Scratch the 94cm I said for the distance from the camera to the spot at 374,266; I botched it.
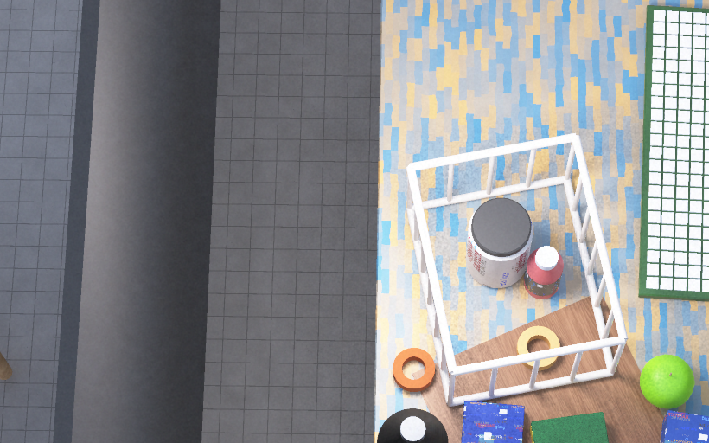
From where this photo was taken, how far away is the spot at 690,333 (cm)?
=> I'd say 287cm.
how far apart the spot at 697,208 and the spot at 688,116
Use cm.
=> approx 14cm
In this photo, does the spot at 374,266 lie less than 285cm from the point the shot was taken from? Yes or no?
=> no
